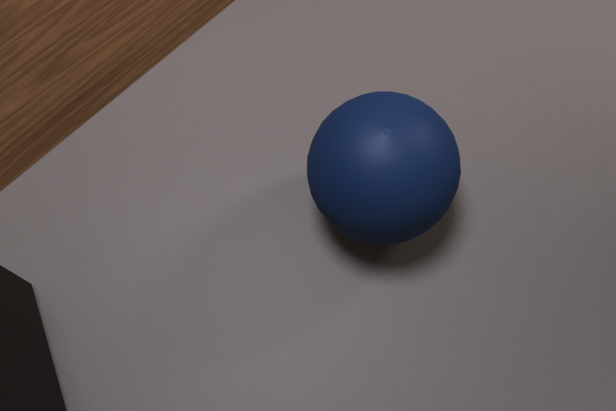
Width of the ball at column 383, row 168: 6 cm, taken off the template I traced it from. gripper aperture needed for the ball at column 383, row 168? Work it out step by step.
Actual span = 6.0 cm (your figure)
No estimate is needed, so the answer is 6.0 cm.
